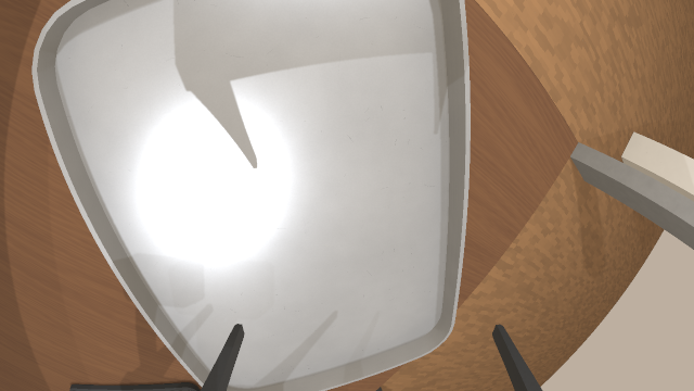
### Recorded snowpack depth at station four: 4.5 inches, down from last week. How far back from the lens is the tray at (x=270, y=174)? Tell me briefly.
6.6 inches or so.

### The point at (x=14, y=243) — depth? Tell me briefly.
Roughly 5.2 inches.

